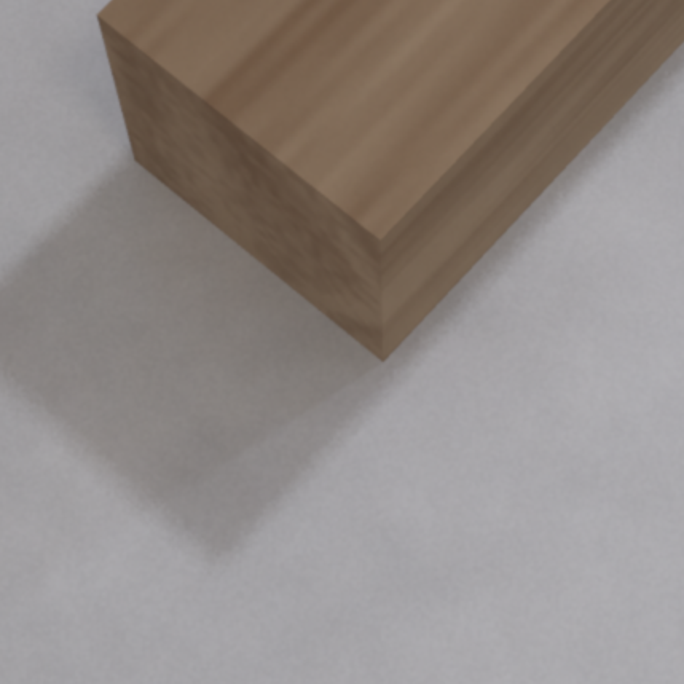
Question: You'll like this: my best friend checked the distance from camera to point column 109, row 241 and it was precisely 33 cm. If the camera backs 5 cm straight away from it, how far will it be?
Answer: 38 cm.

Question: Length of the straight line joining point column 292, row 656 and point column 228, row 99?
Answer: 8 cm.

